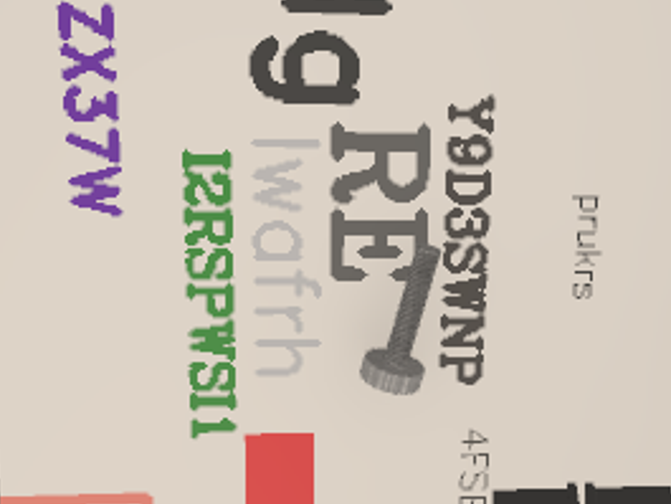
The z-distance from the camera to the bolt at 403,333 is 7.9 in.
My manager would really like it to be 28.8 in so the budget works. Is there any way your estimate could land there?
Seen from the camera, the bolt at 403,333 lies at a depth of 7.9 in.
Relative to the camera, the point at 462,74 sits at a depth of 7.6 in.
